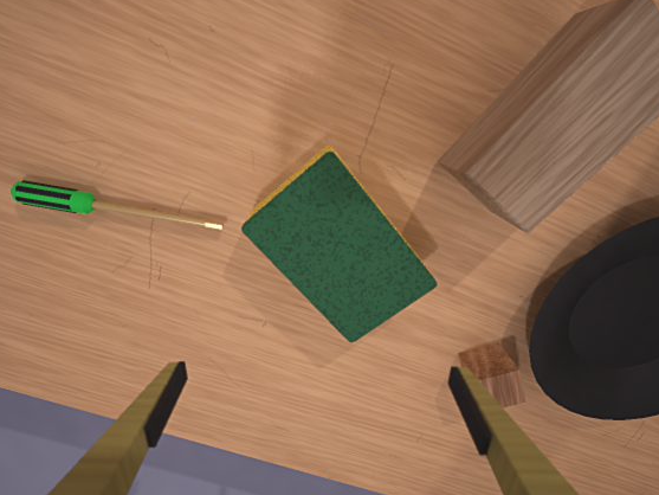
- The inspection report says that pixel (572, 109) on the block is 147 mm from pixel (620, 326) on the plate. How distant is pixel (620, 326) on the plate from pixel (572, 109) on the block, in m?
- 0.147 meters
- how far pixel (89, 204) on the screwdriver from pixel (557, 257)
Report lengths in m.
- about 0.247 meters
